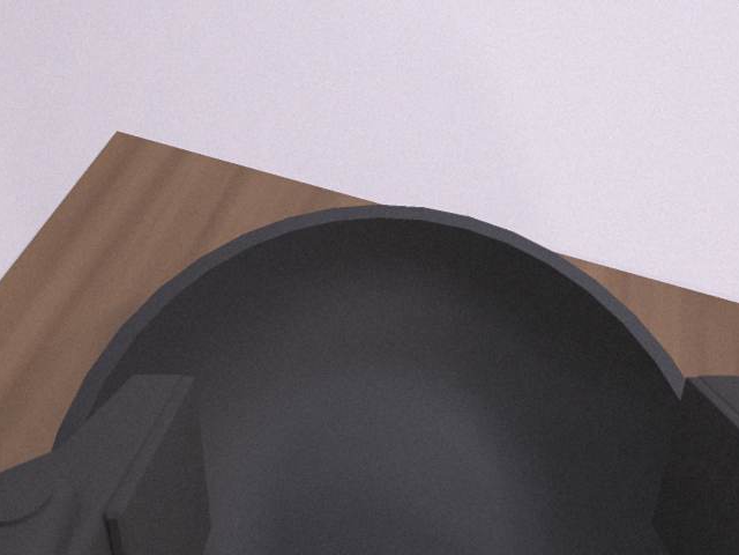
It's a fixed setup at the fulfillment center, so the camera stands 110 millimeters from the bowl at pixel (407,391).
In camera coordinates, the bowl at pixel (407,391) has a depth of 110 millimeters.
